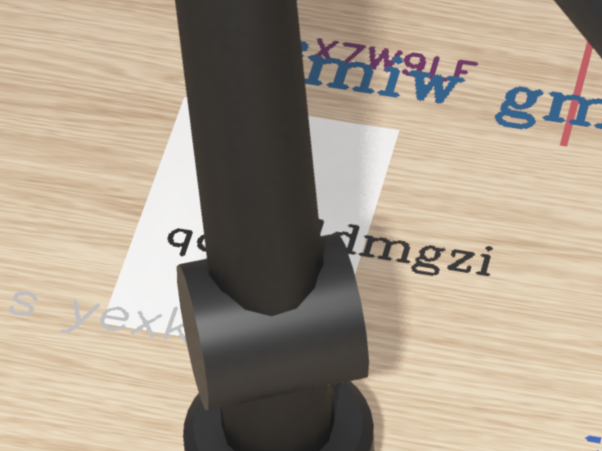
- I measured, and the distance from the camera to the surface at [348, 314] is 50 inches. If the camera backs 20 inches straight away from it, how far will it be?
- 70 inches.
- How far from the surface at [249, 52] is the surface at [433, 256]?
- About 10 inches.
